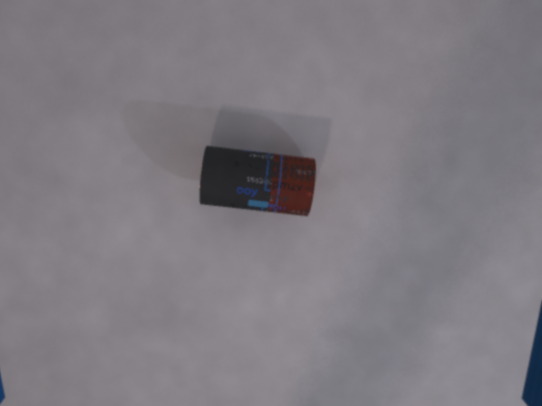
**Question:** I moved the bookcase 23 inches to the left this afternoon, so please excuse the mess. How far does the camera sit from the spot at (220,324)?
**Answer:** 12.6 inches

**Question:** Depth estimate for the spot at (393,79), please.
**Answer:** 10.7 inches

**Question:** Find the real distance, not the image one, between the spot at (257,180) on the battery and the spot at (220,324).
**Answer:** 4.6 inches

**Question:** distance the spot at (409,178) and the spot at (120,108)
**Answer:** 6.8 inches

